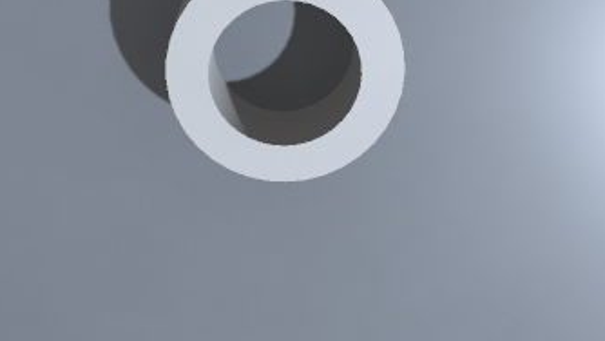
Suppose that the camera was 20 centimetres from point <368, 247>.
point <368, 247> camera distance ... 20 centimetres
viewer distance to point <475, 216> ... 19.7 centimetres
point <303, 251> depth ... 20 centimetres
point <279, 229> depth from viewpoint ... 19.7 centimetres
